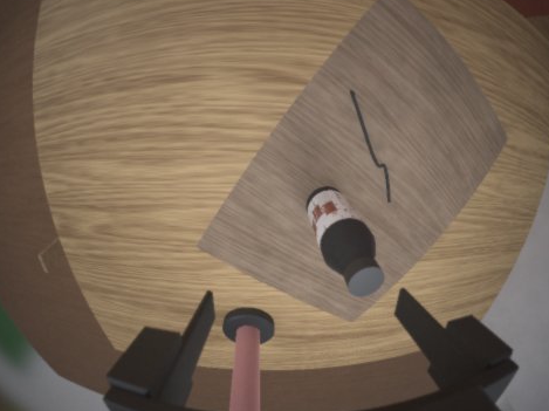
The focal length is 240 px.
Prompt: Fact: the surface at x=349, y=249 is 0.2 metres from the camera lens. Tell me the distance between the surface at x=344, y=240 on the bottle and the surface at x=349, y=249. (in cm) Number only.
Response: 1.1

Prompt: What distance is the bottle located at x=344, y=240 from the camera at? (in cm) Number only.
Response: 20.8

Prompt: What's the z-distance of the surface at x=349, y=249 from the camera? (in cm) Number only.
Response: 20

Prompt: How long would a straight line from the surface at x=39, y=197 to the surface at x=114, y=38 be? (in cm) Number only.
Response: 209.4

